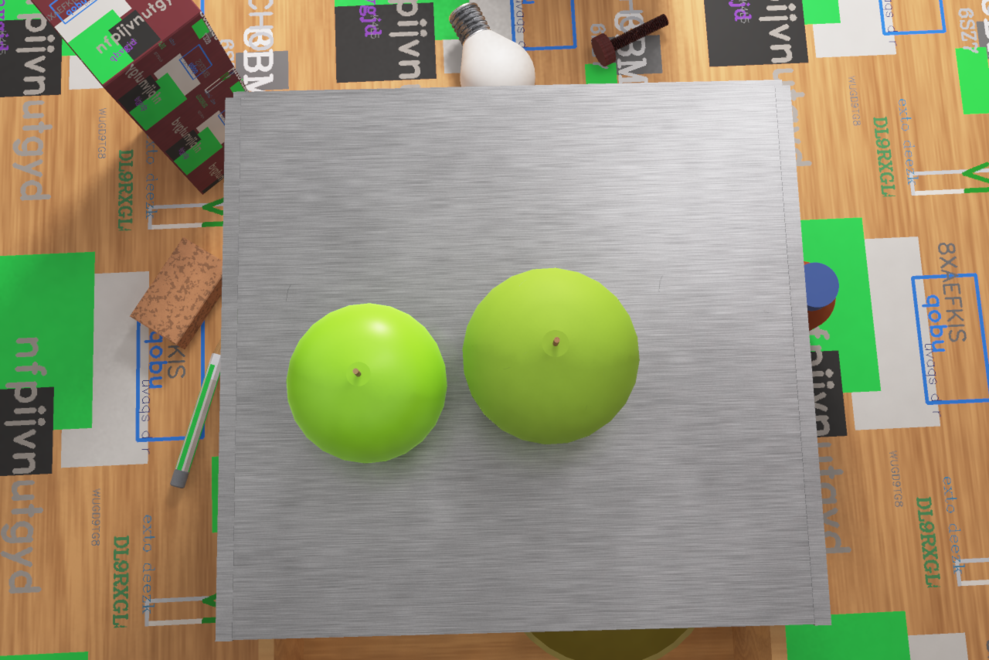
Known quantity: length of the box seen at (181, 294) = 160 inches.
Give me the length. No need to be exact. About 3 inches, going by the photo. Is 160 inches a typo?
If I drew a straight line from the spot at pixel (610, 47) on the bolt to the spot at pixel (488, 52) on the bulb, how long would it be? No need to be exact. ~4 inches
